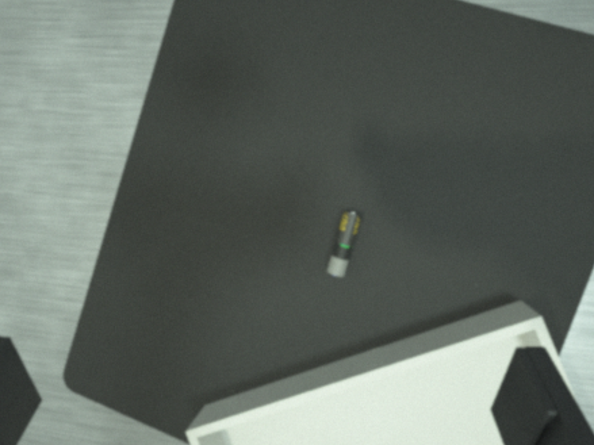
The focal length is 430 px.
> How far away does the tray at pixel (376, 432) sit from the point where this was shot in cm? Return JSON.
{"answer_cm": 35.6}
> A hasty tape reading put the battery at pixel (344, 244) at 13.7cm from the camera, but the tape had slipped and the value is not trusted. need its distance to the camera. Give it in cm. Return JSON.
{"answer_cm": 33.5}
